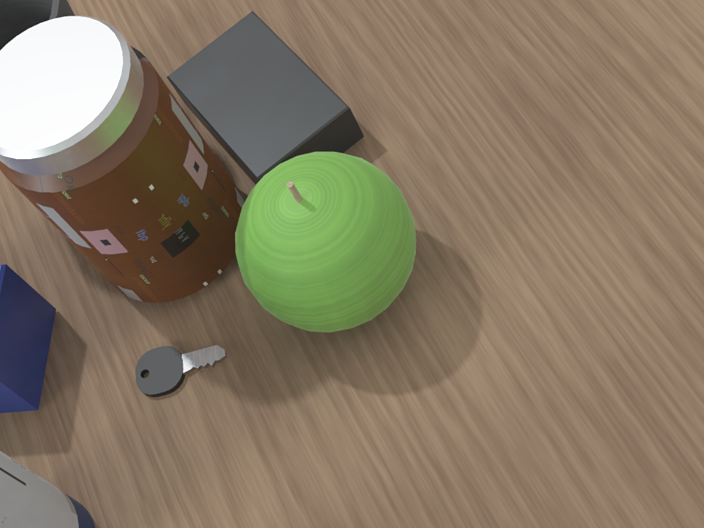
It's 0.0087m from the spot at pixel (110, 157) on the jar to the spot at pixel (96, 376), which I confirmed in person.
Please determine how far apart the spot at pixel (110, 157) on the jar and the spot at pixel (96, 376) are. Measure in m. I think there's been a mix-up: it looks like 0.116m, not 0.0087m.
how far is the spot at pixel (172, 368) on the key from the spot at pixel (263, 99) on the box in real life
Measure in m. It's about 0.122m.
